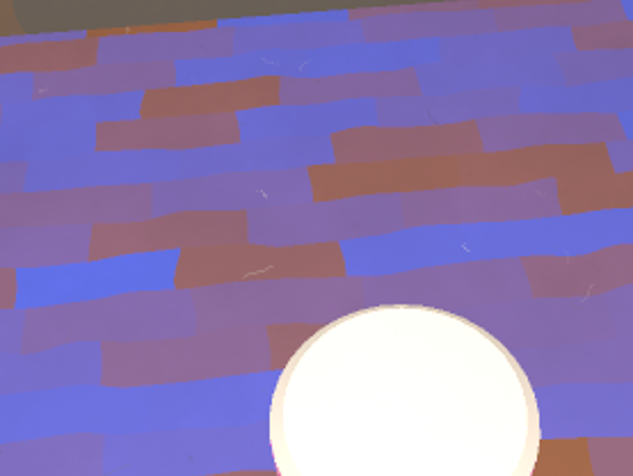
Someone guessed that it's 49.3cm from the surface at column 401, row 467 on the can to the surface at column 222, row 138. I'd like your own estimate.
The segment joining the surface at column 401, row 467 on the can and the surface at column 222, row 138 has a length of 26.5cm.
